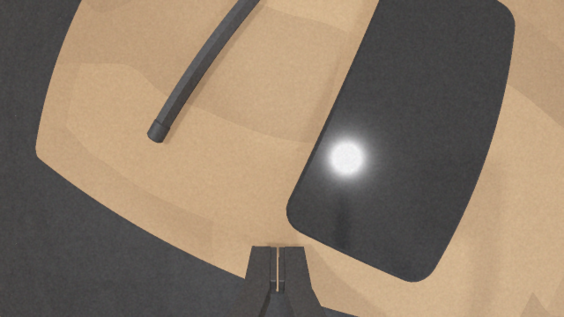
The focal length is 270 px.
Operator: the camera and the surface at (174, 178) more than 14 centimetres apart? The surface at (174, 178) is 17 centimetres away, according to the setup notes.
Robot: yep
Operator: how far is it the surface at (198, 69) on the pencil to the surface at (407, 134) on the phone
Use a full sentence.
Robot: A straight line from the surface at (198, 69) on the pencil to the surface at (407, 134) on the phone would be 13 centimetres long.
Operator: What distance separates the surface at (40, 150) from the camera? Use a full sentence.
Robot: The distance between the lens and the surface at (40, 150) is 21.1 centimetres.
